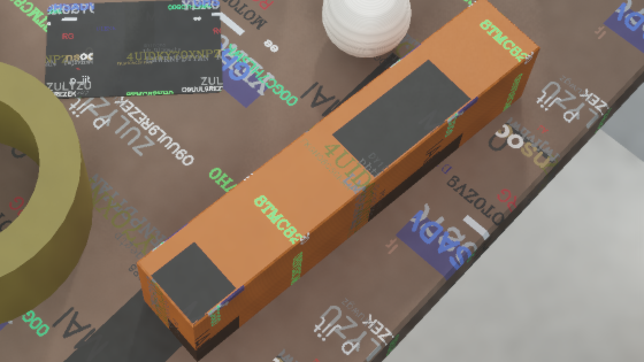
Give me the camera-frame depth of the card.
The camera sees the card at a depth of 61.9 centimetres.

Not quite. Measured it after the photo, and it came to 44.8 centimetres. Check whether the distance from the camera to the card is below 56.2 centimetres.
yes

